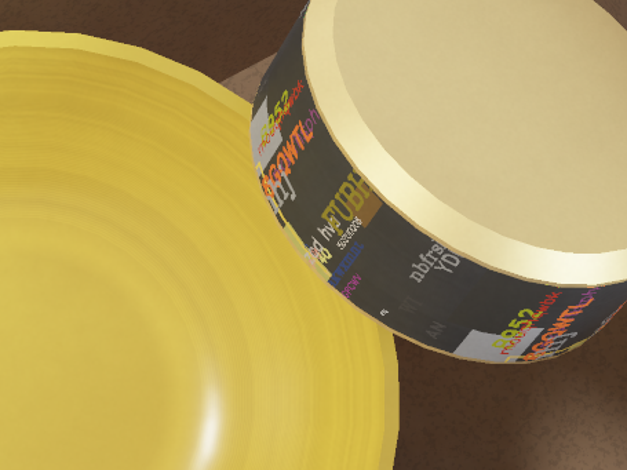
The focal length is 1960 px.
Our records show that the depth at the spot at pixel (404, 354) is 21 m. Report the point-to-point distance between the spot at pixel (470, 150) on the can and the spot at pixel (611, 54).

2 in

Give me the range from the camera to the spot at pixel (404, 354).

Roughly 20.7 in. The 21 m figure must have the wrong number or unit.

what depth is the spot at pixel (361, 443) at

15.6 in

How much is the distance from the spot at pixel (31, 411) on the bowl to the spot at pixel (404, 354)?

5.6 in

